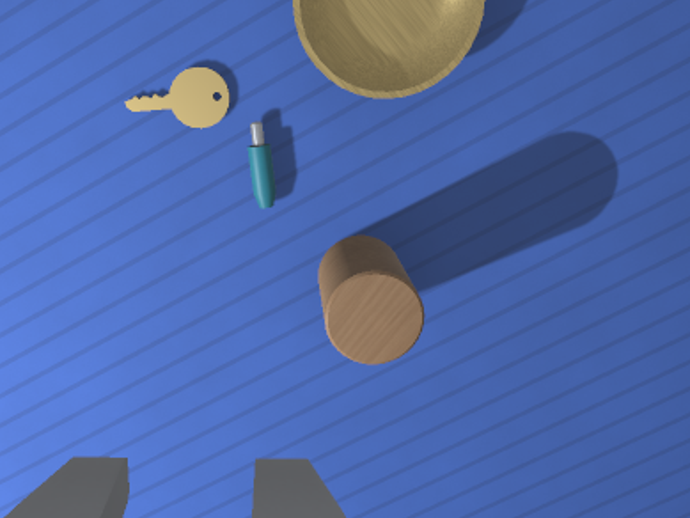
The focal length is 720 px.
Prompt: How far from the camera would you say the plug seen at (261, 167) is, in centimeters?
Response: 33

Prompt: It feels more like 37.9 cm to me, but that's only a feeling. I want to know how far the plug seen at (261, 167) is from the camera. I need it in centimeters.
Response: 33

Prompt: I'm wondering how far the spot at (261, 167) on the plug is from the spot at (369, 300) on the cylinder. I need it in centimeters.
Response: 8.4

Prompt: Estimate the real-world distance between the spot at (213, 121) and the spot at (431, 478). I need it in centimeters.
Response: 22.1

